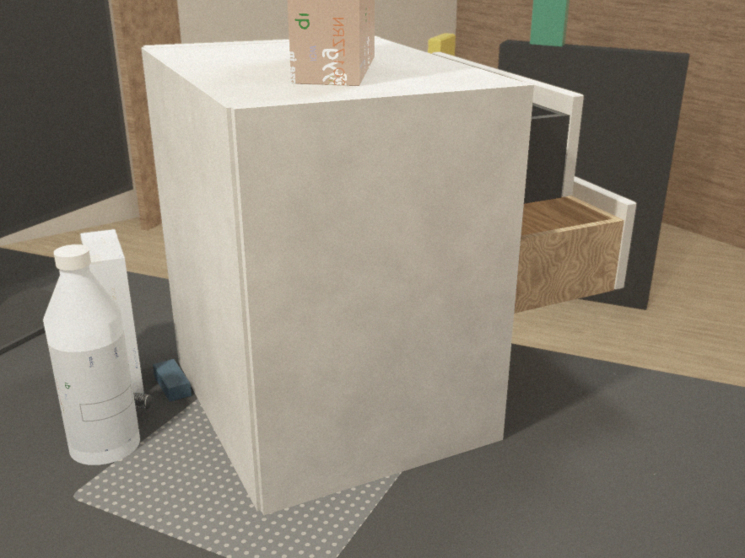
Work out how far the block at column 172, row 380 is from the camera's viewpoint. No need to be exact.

91 cm

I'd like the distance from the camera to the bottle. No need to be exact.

75 cm

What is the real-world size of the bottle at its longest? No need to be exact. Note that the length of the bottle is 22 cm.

22 cm

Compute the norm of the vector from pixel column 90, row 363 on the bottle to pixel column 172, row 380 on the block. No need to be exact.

16 cm

